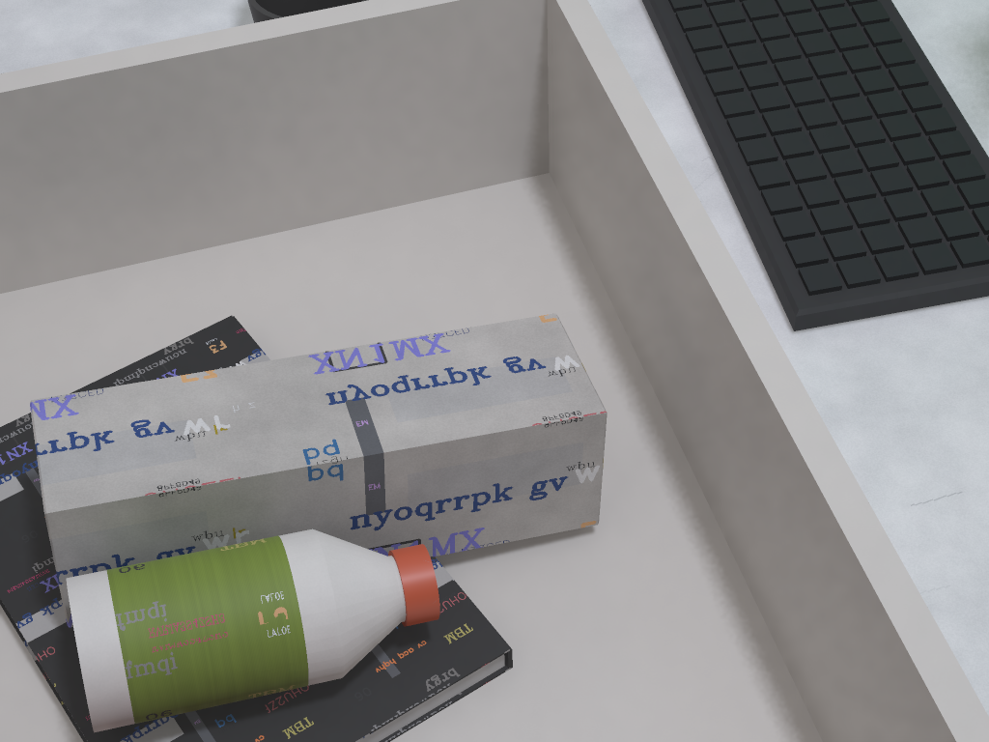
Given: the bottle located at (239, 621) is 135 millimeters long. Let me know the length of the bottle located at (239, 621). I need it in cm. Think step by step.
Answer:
Actual size ~ 13.5 cm (your figure)
No estimate is needed, so the answer is 13.5 cm.
